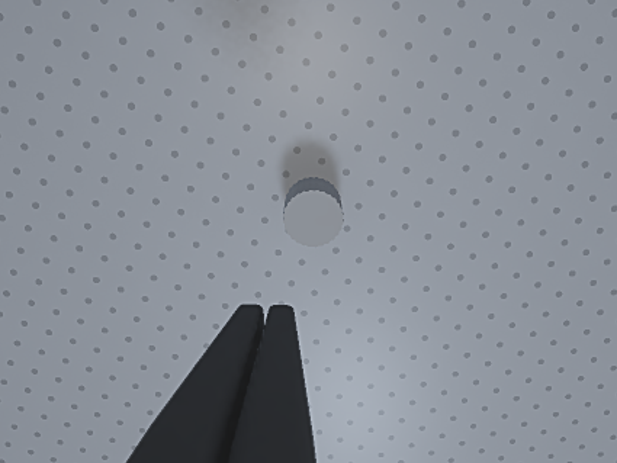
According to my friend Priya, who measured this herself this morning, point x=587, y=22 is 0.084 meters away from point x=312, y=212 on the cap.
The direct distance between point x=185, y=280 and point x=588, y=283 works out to 0.117 meters.
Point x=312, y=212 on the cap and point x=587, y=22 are 0.084 meters apart.
